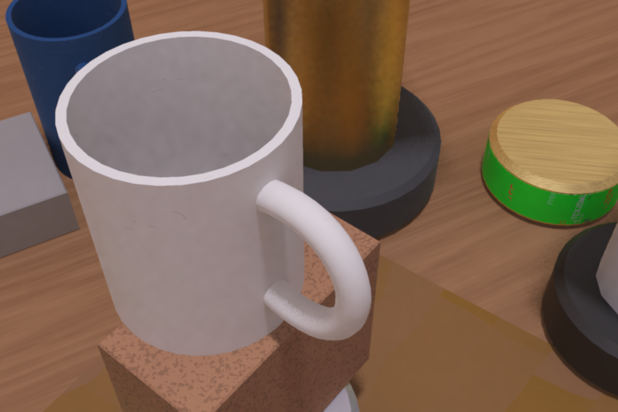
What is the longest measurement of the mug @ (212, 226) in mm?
I make the mug @ (212, 226) about 104 mm.

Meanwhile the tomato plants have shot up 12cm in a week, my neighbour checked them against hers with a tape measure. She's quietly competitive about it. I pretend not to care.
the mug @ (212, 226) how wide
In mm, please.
It's about 66 mm across.

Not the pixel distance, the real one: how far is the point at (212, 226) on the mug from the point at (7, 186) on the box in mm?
Looks like 267 mm.

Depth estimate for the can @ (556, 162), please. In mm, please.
The can @ (556, 162) sits about 434 mm away.

